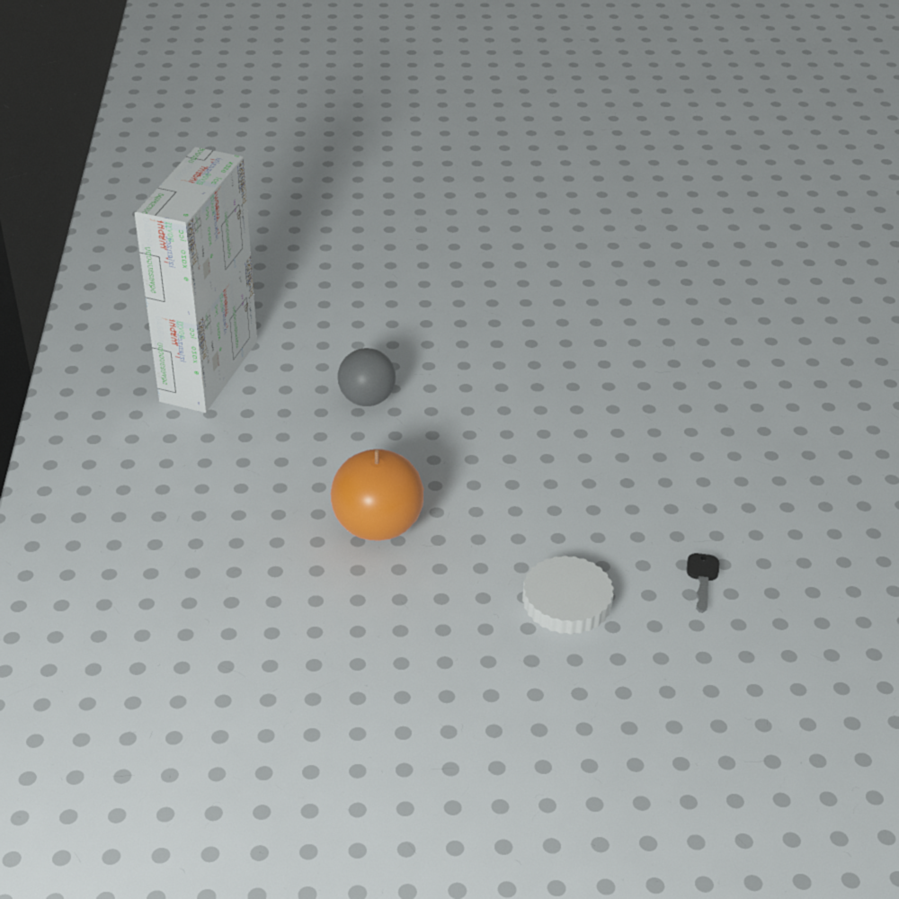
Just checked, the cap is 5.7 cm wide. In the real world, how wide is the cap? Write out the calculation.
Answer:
Actual size = 5.7 cm (as stated)
There's nothing to calculate: the width is 5.7 cm.
